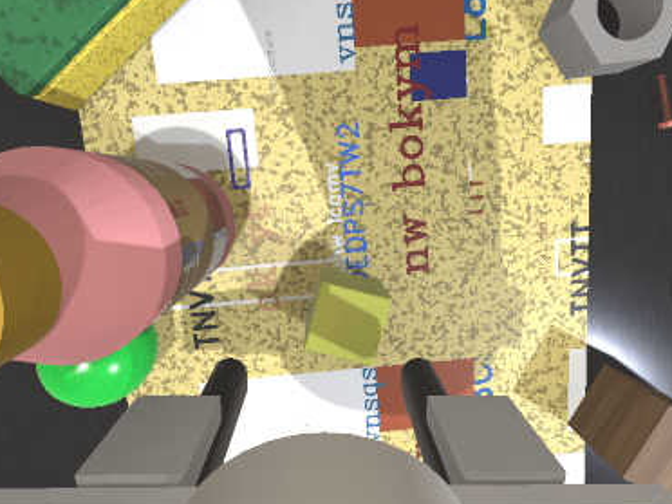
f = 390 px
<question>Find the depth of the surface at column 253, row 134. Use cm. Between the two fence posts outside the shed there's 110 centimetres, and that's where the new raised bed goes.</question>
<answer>15.6</answer>
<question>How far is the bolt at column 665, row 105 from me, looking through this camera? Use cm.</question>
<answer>15.7</answer>
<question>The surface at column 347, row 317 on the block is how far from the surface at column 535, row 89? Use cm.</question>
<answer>12.1</answer>
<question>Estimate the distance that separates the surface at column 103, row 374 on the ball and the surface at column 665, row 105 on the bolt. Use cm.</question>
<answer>23.9</answer>
